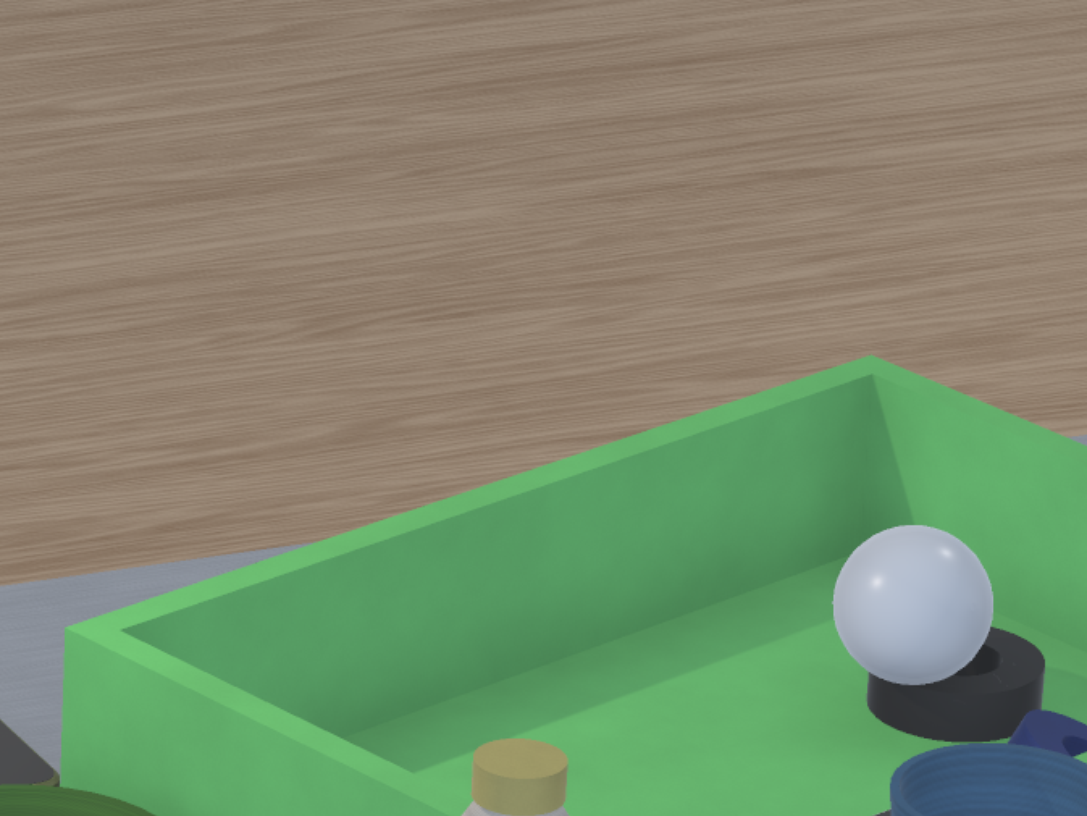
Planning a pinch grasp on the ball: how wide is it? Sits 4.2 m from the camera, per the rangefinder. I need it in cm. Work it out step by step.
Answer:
Distance from the camera ≈ 420.0 cm (your figure)
Opposite edges: (834, 605), (992, 605)
Size in the image = 992 − 834 = 158 px
Focal length ≈ 8590 px
Actual size = distance from the camera × size in the image ÷ focal length = 420.0 × 158 ÷ 8590 = 7.7 cm
